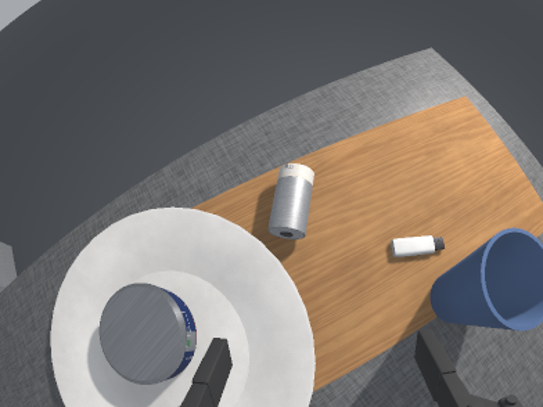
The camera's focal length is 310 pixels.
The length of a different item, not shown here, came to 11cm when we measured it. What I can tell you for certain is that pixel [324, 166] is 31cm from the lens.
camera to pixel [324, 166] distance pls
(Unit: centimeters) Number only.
31
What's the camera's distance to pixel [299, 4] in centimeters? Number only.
180.6
